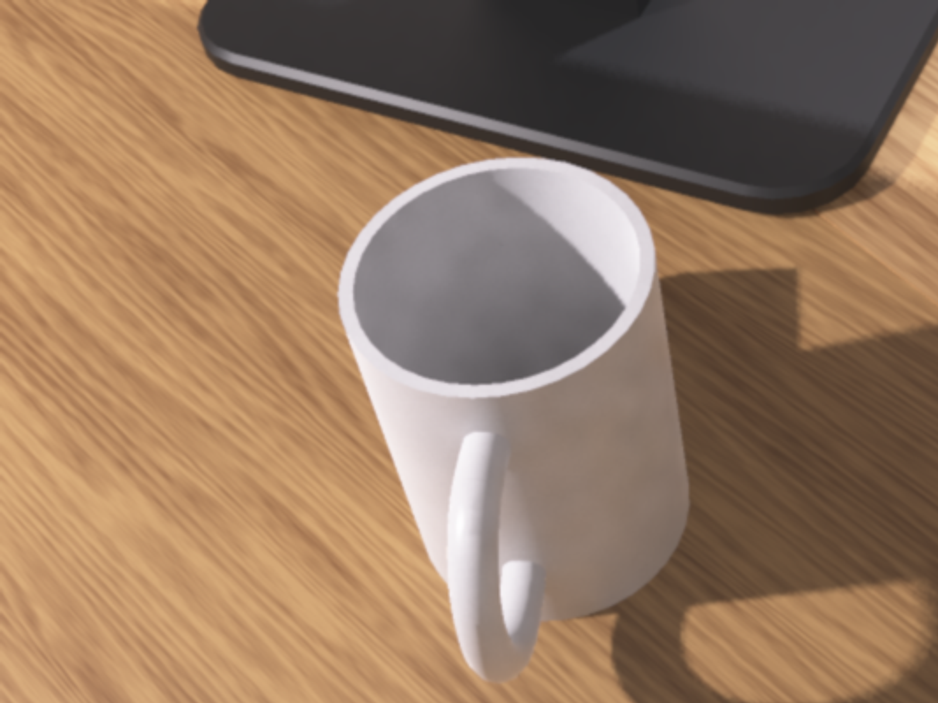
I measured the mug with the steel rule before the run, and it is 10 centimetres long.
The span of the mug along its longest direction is 10 centimetres.
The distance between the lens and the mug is 33.1 centimetres.
